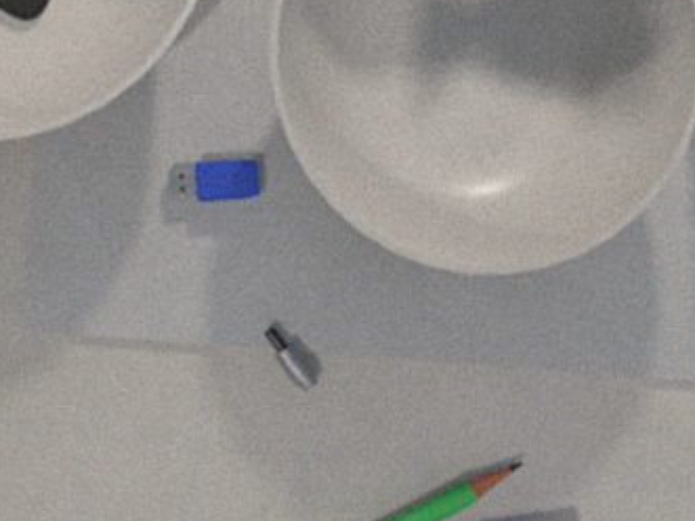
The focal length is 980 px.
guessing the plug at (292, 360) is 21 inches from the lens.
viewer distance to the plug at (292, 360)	17 inches.
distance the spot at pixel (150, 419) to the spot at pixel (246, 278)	3 inches.
